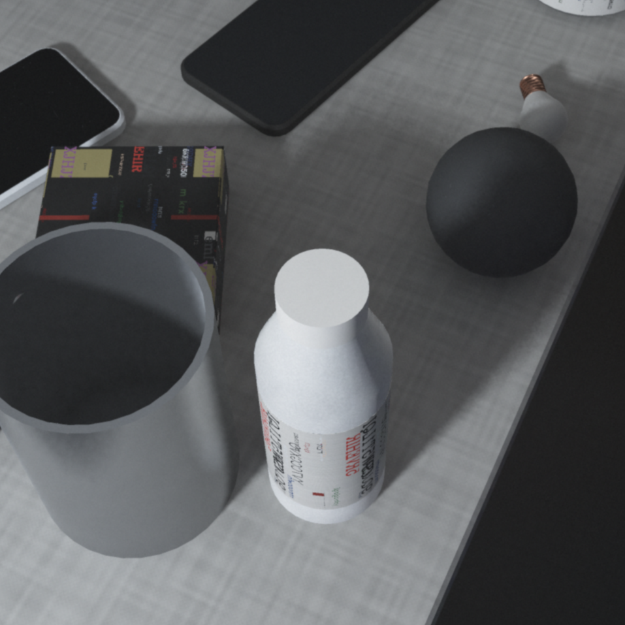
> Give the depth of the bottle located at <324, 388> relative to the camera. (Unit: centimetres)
Roughly 37.9 cm.
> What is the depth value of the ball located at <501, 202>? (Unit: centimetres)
The depth is 47.7 cm.
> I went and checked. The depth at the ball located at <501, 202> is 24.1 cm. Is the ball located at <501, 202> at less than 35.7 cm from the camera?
Yep
